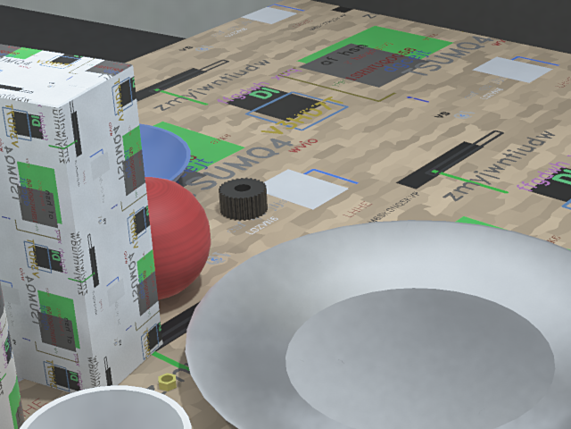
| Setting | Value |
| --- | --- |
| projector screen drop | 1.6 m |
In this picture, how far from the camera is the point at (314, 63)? approx. 1.133 m
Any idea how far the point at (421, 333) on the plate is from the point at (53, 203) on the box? approx. 0.231 m
